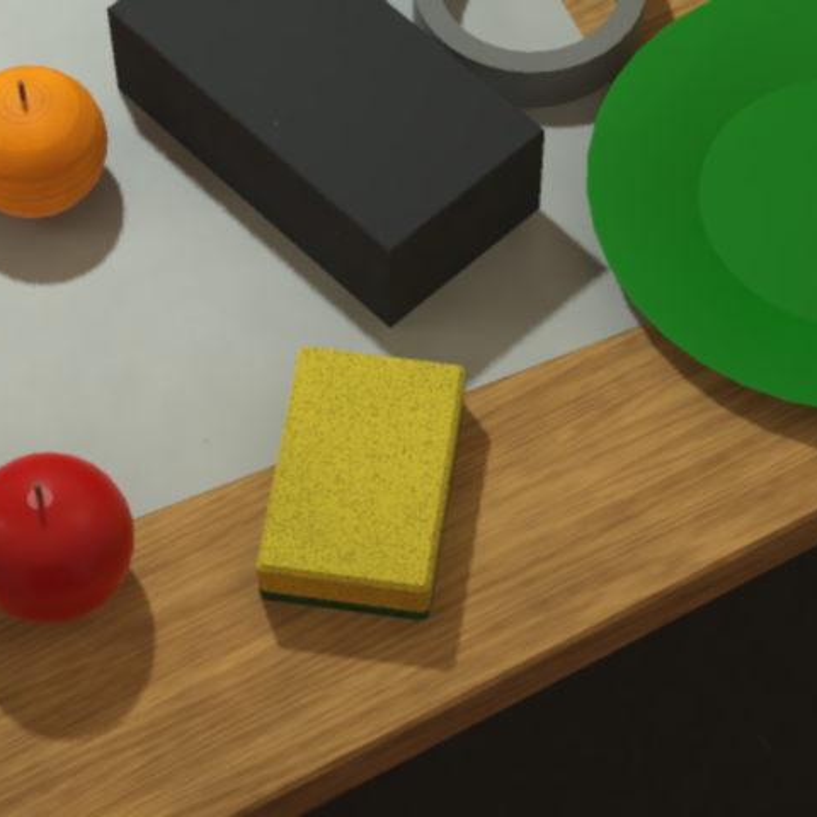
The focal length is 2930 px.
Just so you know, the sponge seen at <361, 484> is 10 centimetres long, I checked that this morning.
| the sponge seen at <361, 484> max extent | 10 centimetres |
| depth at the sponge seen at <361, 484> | 108.9 centimetres |
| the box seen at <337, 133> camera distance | 113.7 centimetres |
